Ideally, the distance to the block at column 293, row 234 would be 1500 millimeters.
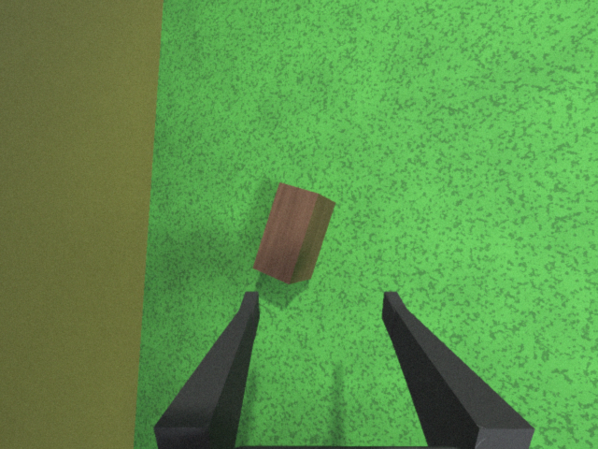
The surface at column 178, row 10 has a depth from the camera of 407 millimeters.
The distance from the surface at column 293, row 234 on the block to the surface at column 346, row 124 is 130 millimeters.
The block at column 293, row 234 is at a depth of 254 millimeters.
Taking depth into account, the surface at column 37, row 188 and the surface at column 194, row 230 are 2044 millimeters apart.
